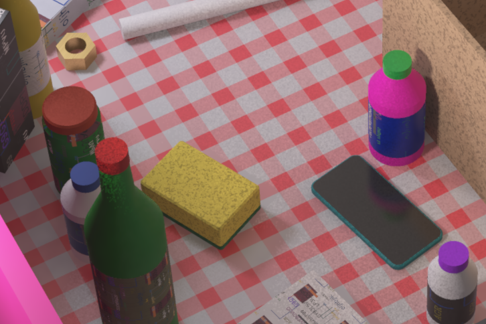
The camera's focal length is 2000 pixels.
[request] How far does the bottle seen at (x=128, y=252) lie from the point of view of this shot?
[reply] 1.87 m
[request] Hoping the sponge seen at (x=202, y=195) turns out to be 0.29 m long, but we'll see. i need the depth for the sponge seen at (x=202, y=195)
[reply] 2.1 m
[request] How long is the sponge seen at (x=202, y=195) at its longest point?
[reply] 0.12 m
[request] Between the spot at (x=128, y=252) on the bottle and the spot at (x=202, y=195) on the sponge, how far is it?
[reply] 0.24 m
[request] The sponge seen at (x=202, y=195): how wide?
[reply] 0.08 m
